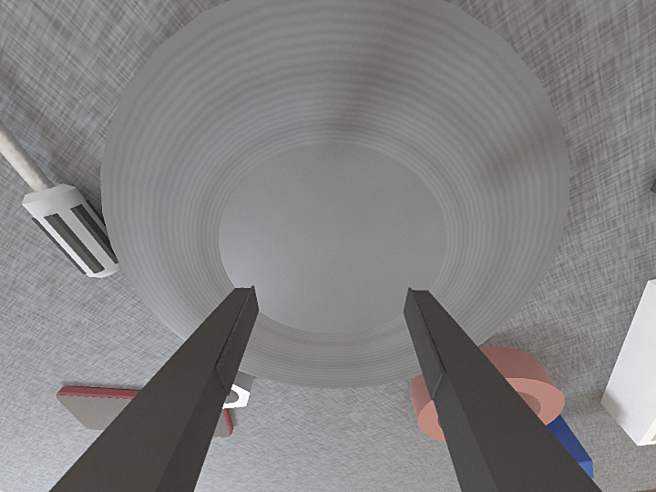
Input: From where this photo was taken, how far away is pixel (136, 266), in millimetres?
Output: 130 millimeters
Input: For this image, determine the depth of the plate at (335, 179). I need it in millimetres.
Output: 116 millimeters
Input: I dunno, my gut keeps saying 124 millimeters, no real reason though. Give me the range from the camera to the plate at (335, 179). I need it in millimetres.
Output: 116 millimeters
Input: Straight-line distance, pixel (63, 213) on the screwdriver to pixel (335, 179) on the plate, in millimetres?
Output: 127 millimeters
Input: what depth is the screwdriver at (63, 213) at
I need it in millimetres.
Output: 113 millimeters
